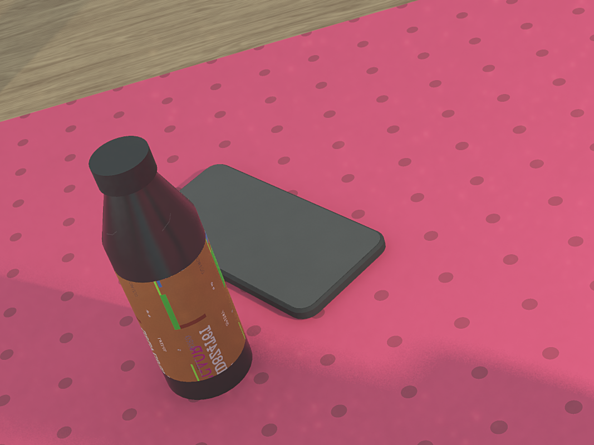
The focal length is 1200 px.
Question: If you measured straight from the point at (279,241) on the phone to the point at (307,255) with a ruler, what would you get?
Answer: Approximately 24 mm.

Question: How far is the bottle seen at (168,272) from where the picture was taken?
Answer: Approximately 585 mm.

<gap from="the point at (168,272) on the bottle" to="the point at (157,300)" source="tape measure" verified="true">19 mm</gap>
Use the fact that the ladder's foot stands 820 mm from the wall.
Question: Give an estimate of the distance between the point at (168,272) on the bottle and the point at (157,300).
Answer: 19 mm.

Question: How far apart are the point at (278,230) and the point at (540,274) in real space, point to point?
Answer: Approximately 162 mm.

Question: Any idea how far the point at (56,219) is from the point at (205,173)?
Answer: Approximately 107 mm.

